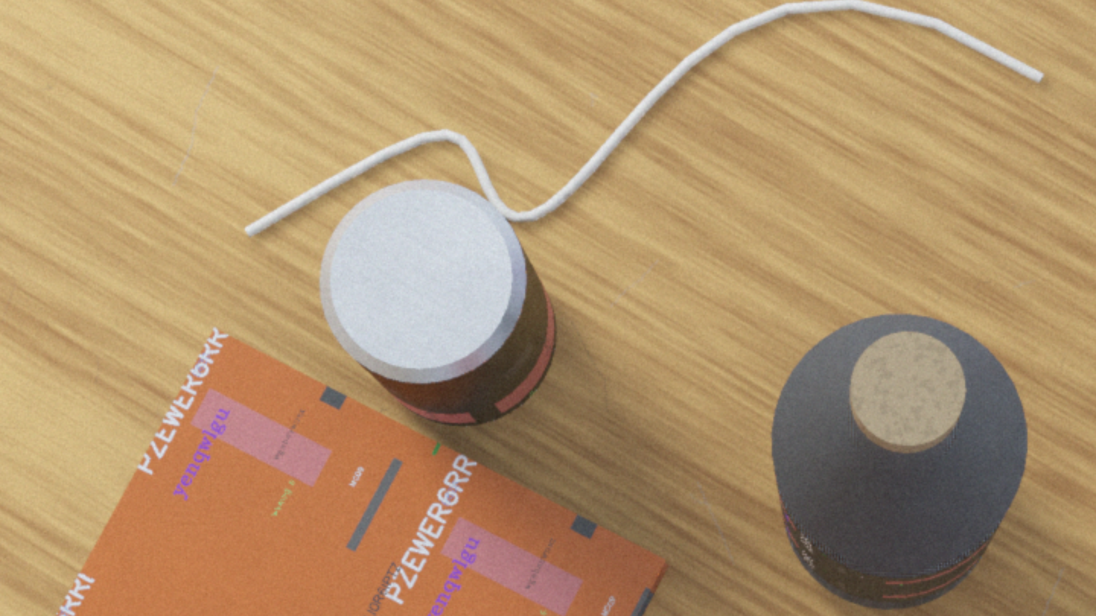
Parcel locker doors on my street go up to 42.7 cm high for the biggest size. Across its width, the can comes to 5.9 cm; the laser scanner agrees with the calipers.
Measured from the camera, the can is 95.1 cm away.
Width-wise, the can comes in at 5.9 cm.
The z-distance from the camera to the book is 103 cm.
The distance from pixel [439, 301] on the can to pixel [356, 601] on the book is 13 cm.
